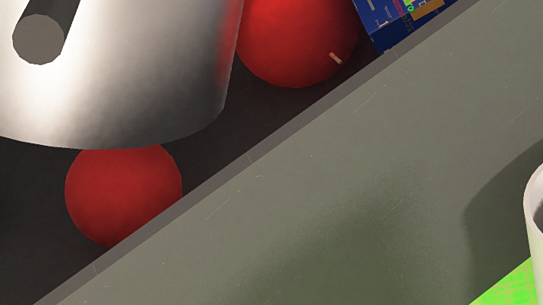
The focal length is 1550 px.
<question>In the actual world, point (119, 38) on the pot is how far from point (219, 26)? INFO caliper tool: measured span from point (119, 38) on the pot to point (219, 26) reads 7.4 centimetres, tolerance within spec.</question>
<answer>It comes to 7.4 centimetres.</answer>
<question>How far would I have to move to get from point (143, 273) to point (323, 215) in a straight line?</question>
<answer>I get 10.8 centimetres.</answer>
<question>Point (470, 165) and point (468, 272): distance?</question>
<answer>9.2 centimetres</answer>
